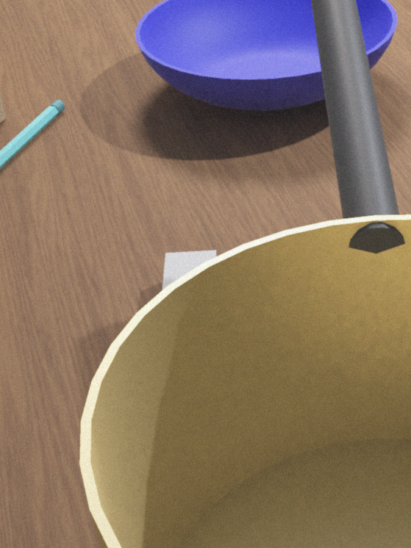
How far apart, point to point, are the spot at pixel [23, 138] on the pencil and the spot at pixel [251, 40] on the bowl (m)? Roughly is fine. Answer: 0.2 meters.
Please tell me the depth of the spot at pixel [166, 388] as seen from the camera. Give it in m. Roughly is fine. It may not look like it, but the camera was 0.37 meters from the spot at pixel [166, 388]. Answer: 0.37 meters.
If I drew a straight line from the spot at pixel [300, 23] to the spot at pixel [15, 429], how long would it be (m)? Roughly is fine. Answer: 0.43 meters.
